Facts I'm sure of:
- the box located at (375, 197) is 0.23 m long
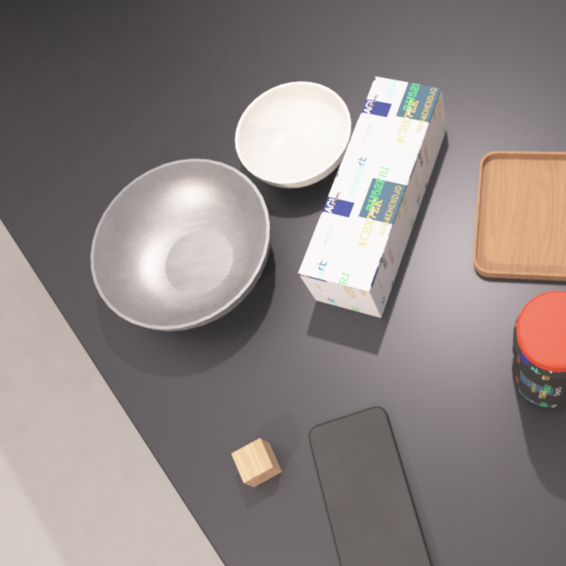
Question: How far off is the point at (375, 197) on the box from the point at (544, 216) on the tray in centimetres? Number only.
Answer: 17.1

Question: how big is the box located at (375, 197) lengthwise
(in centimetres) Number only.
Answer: 23

